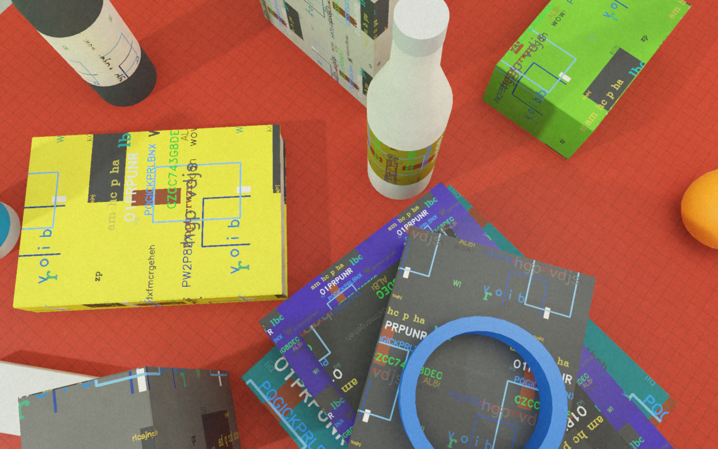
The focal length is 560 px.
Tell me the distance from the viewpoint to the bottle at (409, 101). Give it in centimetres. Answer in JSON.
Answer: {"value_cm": 35.6}
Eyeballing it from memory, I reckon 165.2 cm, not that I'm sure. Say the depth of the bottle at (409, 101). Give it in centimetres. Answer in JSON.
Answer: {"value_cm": 35.6}
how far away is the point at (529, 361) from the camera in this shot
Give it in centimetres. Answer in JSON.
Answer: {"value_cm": 33.2}
